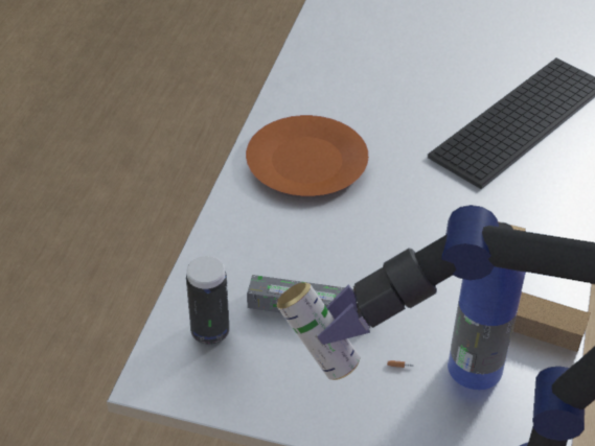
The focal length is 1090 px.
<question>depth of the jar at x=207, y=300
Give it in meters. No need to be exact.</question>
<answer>1.7 metres.</answer>
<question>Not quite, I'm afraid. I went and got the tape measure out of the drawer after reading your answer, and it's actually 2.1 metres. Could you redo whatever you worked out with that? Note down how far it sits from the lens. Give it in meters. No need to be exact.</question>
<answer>2.1 metres.</answer>
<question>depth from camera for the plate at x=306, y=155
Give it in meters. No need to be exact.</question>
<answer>2.6 metres.</answer>
